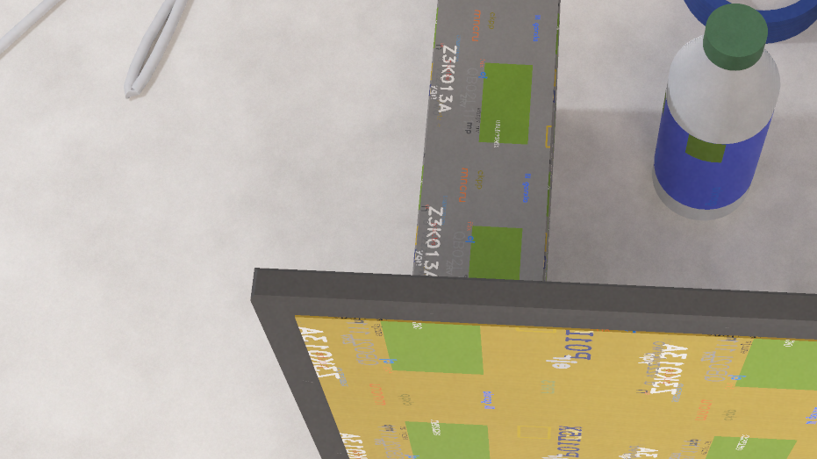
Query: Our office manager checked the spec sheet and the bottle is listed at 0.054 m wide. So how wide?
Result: 0.054 m
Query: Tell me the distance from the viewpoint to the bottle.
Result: roughly 0.747 m
